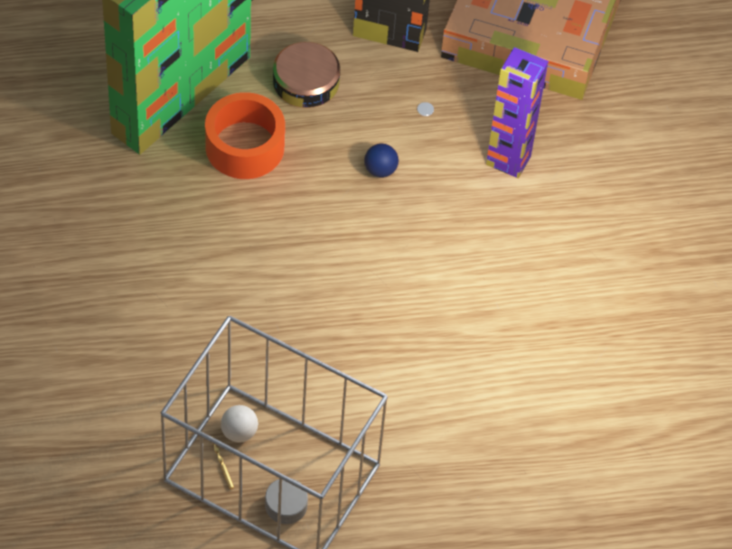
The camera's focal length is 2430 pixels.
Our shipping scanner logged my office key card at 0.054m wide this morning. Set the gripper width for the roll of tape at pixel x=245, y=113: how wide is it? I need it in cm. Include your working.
Depth ~ 299.2 cm
Endpoints: (205, 135), (284, 135)
Apparent span = 284 - 205 = 79 px
Physical span = depth * apparent span / focal length = 299.2 * 79 / 2430 = 9.7 cm
